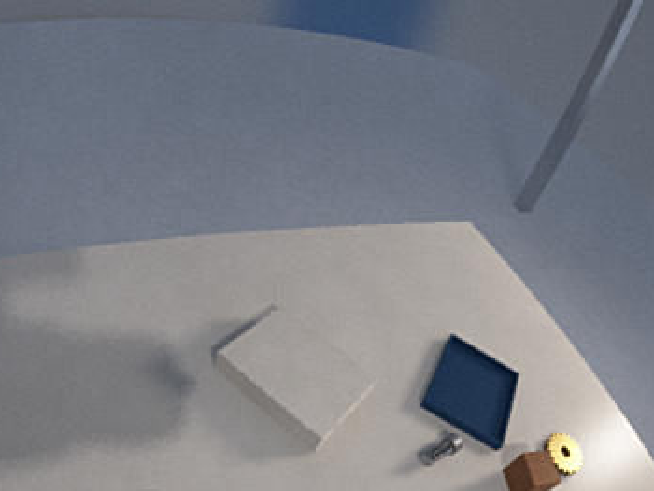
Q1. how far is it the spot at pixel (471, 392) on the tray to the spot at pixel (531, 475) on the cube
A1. Approx. 11.9 cm.

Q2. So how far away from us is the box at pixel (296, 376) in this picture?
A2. Approx. 40.3 cm.

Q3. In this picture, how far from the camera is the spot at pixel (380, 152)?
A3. Approx. 265.3 cm.

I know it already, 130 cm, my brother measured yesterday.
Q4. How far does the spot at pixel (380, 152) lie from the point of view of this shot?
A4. 130 cm.

